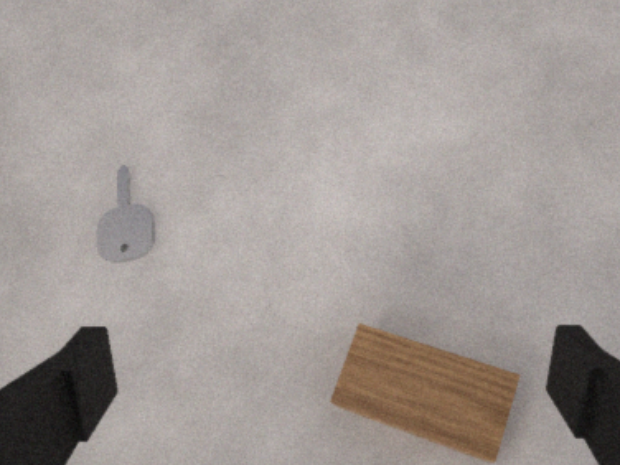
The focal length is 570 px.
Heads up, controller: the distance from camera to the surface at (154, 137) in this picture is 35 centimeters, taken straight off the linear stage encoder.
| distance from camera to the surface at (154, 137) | 35 centimeters |
